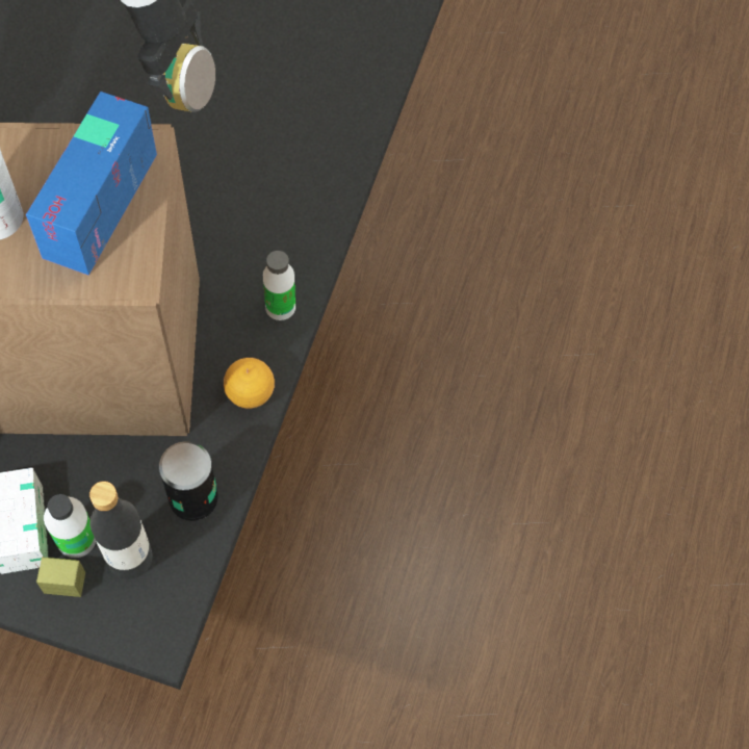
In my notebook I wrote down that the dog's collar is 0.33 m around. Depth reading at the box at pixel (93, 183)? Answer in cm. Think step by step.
Actual size ≈ 20.4 cm
Opposite edges: (48, 260), (137, 103)
Size in the image = √((137 − 48)² + (260 − 103)²) = 180 px
Focal length ≈ 1290 px
Depth = focal length × actual size ÷ size in the image = 1290 × 20.4 ÷ 180 = 146.2 cm
